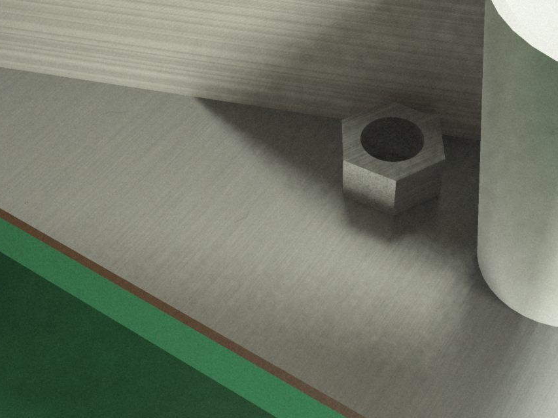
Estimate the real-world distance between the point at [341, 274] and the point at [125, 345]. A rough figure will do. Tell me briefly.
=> Looks like 31 in.
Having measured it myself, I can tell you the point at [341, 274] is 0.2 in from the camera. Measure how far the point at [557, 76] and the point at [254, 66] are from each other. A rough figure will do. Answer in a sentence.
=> My estimate is 6 in.
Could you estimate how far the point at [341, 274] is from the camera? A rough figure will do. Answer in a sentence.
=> 0.2 in can't be right. It looks like about 10 in.
